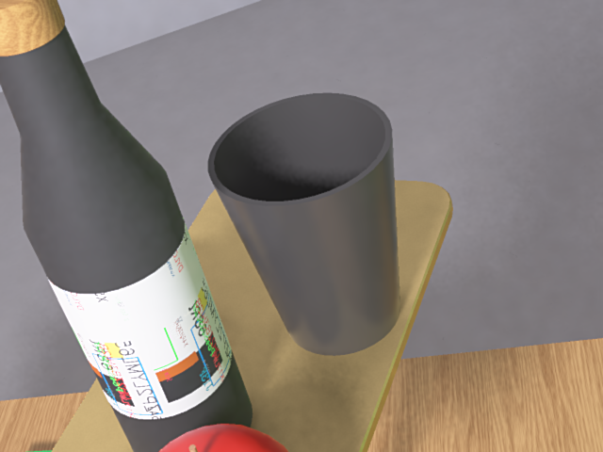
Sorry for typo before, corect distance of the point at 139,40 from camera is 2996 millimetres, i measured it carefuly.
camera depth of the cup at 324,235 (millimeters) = 458
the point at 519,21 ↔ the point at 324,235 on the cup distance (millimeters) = 2314
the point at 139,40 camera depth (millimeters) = 2996
